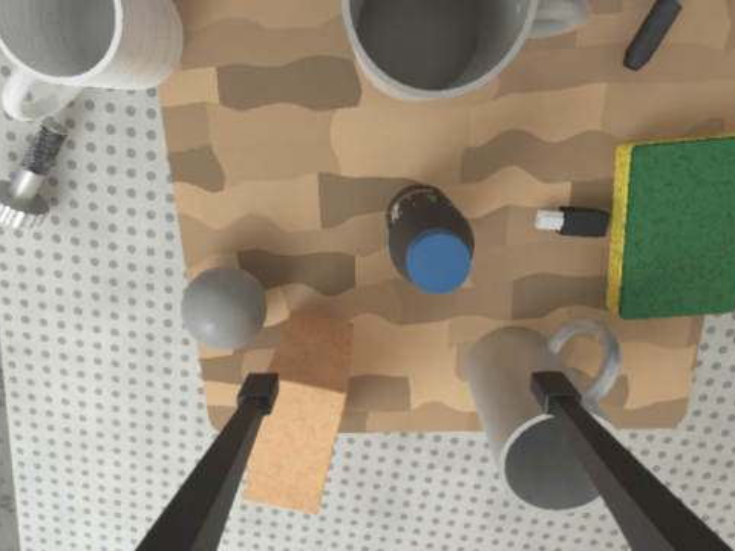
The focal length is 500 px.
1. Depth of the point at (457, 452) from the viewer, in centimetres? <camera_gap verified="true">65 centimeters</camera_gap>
65
